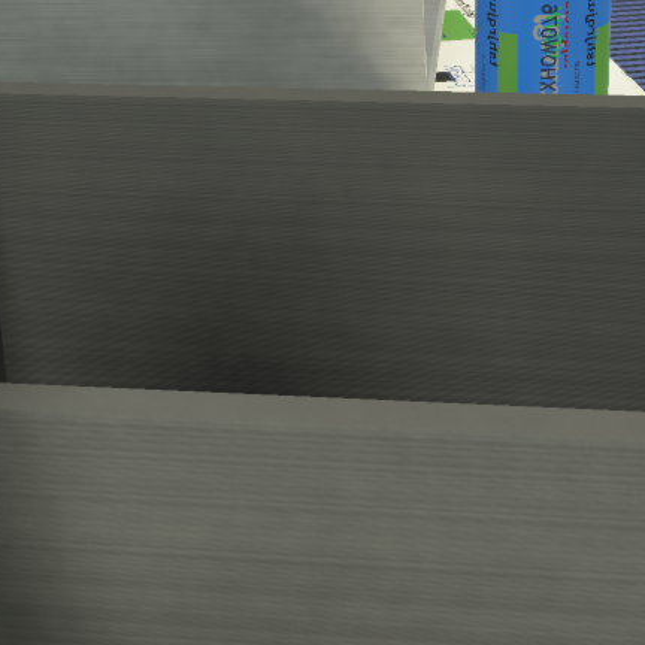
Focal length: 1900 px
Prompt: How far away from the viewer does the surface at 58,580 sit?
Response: That's 14.6 in.

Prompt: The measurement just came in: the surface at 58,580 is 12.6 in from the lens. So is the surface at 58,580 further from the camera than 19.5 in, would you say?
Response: No.

